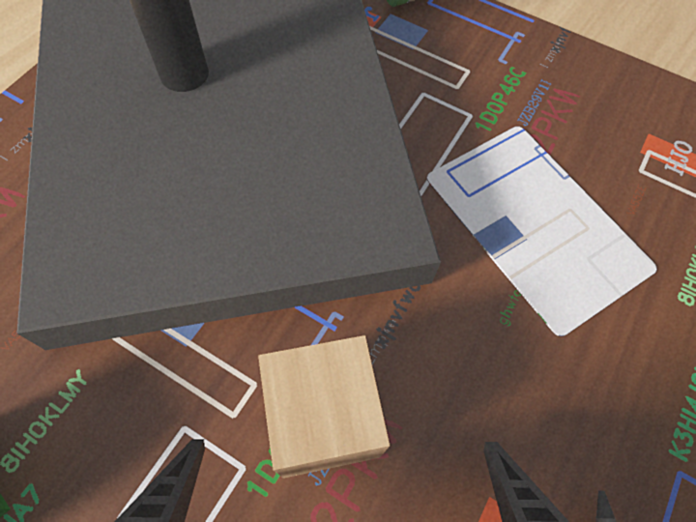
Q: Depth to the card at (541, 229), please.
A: About 8.6 inches.
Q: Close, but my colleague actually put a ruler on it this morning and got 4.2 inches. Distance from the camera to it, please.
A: It's 4.2 inches away.
